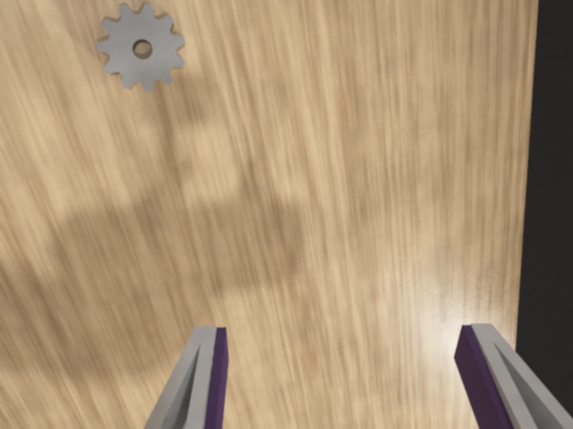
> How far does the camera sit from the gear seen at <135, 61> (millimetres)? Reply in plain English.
Looks like 326 mm.
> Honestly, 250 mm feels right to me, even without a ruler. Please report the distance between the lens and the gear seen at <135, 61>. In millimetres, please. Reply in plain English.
Somewhere near 326 mm.
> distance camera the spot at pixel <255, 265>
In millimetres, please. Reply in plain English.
It's roughly 440 mm from the lens.
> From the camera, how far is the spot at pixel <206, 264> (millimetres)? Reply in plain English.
Roughly 426 mm.
